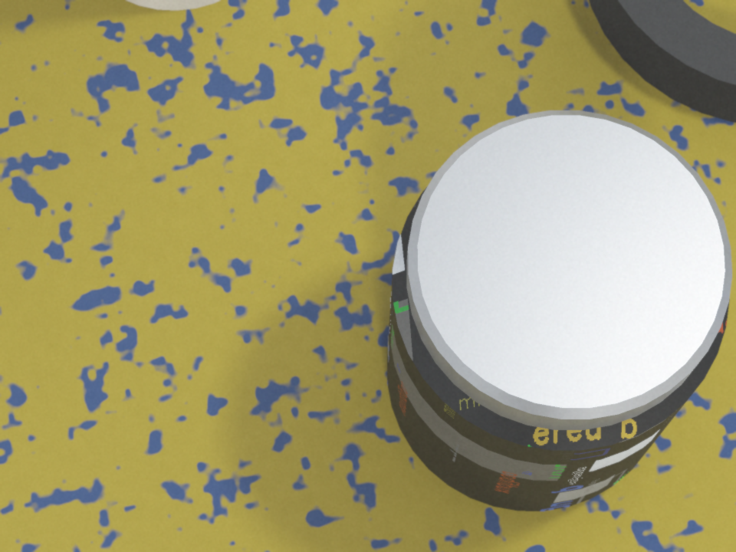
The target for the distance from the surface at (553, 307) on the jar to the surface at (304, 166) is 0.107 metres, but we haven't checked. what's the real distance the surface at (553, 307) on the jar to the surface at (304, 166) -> 0.141 metres.
